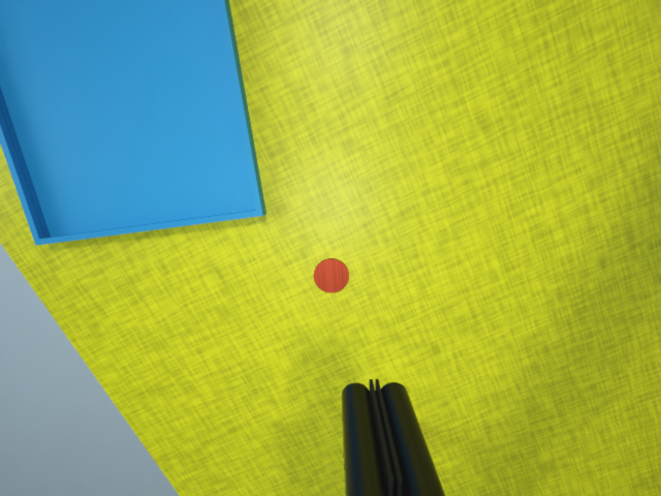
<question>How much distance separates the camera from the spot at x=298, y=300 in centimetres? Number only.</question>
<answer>21.9</answer>
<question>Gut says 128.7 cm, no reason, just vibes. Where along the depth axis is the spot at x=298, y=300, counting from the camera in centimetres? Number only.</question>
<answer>21.9</answer>
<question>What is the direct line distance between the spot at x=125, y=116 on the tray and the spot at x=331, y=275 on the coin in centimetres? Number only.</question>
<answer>17</answer>
